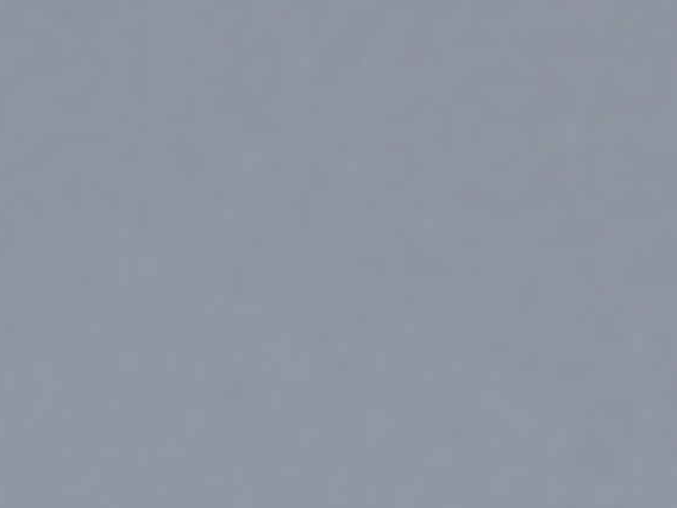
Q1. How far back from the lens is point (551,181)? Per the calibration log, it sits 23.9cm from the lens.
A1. 23.9cm.

